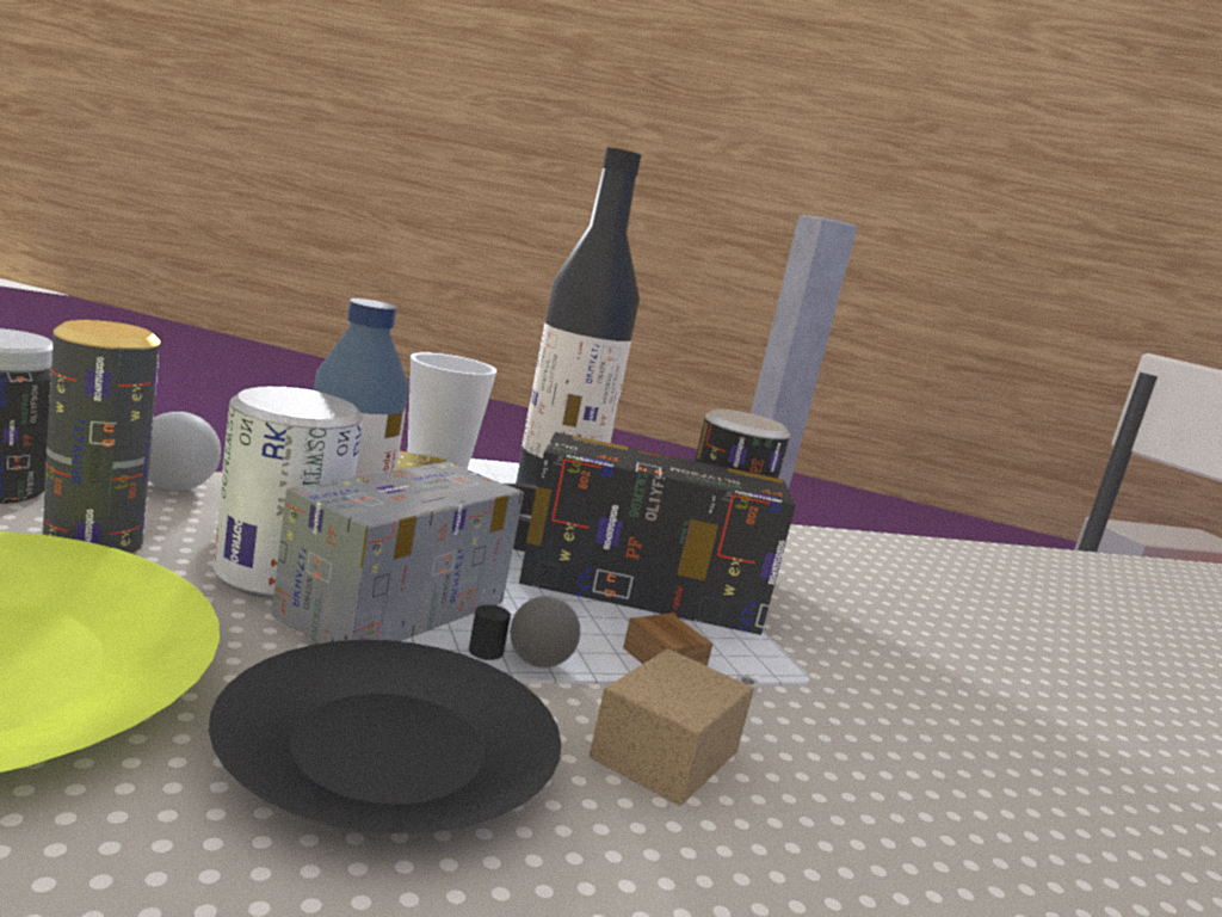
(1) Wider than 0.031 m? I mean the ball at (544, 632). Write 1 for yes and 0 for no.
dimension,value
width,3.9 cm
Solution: 1
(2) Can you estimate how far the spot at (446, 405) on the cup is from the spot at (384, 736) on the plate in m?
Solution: 0.408 m
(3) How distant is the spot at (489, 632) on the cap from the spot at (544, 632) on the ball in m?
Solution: 0.034 m
